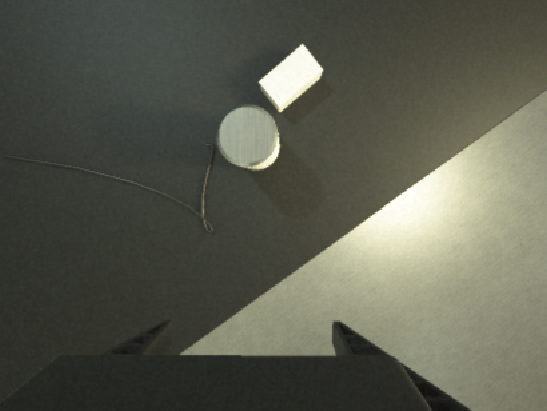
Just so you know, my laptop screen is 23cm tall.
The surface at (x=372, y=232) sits 131.6cm from the camera.
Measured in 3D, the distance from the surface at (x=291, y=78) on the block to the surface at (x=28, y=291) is 48.6cm.
